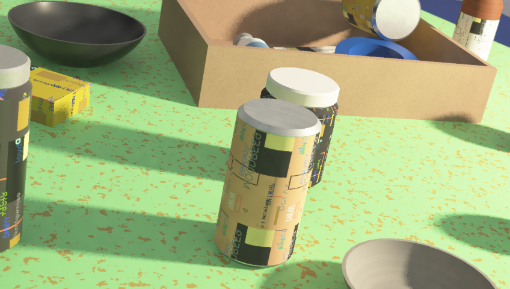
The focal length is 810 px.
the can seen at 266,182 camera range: 60.9 cm.
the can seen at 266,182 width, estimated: 6.4 cm.
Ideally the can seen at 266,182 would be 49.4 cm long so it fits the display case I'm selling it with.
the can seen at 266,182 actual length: 13.3 cm.
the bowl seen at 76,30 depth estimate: 105.2 cm.
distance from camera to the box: 81.2 cm.
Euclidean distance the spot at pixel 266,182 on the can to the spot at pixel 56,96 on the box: 30.1 cm.
